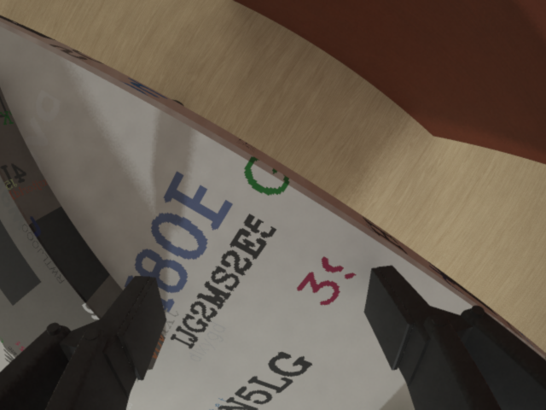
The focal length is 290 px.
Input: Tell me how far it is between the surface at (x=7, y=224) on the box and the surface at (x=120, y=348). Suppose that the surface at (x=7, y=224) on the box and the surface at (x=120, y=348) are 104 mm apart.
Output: 104 mm
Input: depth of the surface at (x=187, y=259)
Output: That's 157 mm.
